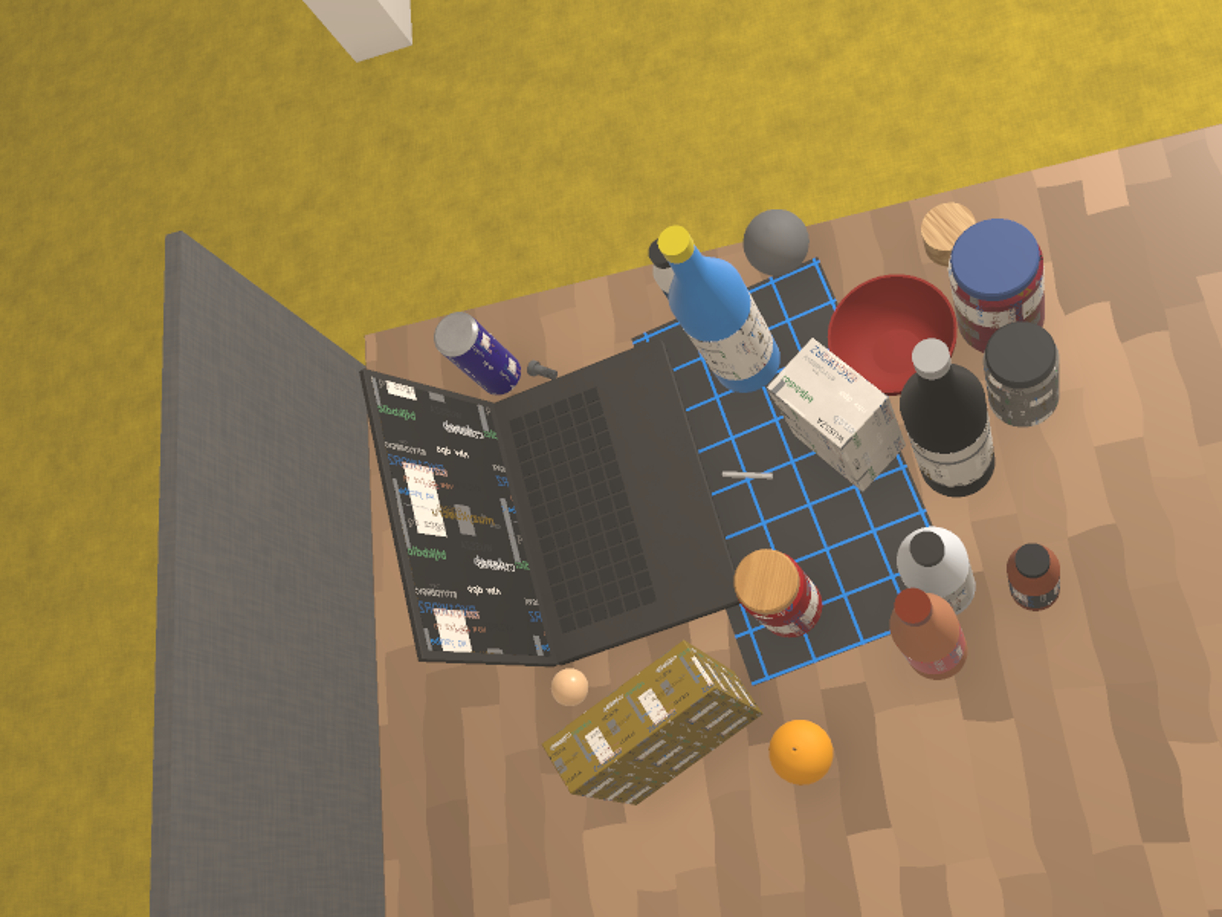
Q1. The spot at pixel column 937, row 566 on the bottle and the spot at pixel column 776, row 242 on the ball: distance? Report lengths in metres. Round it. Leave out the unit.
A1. 0.42

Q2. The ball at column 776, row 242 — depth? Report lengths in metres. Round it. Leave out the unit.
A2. 1.39

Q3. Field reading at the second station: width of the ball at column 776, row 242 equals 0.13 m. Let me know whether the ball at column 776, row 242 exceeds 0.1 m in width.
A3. yes

